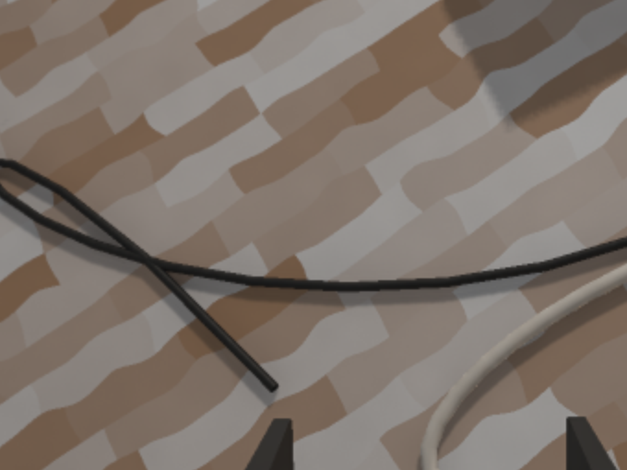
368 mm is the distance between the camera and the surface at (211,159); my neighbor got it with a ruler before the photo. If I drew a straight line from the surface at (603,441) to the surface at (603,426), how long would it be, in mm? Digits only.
5

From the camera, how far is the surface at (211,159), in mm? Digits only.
368

